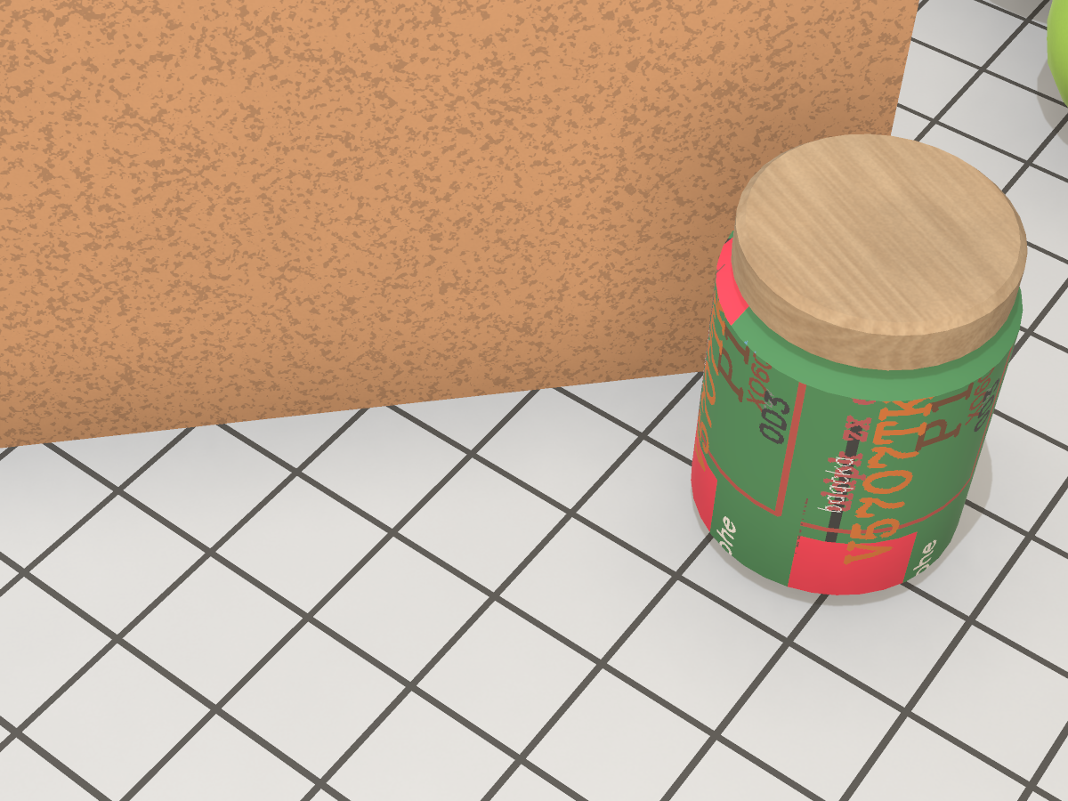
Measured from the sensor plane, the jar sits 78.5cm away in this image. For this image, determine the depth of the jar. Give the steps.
Depth ≈ 78.5 cm (given)
So the depth is 78.5 cm.
